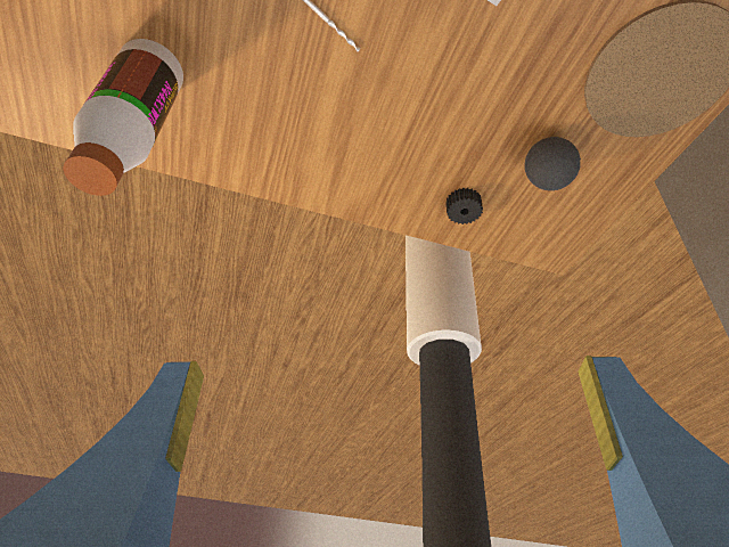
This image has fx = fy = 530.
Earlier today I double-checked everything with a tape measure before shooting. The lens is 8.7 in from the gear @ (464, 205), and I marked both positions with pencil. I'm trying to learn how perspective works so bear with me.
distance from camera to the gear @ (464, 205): 8.7 in
